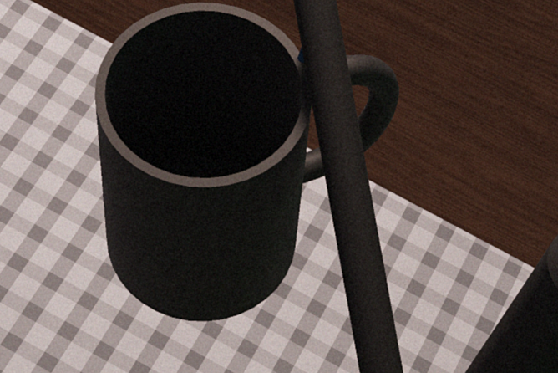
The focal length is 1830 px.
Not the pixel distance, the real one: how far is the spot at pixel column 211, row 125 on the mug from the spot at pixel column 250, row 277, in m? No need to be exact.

0.06 m

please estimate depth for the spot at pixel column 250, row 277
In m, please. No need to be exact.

0.6 m

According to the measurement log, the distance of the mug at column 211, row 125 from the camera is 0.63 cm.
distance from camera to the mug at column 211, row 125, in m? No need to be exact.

That 0.63 cm doesn't fit this picture. I'd estimate 0.63 m.

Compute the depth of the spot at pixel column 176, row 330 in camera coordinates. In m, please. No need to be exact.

0.75 m

